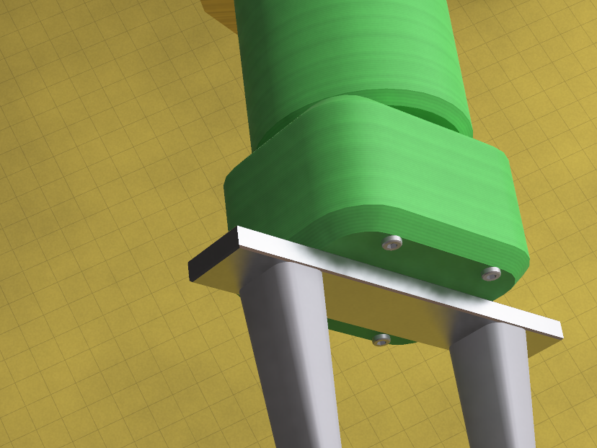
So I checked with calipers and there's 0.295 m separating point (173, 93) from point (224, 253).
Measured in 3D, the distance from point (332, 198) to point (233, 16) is 0.15 m.
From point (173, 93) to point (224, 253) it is 0.295 m.
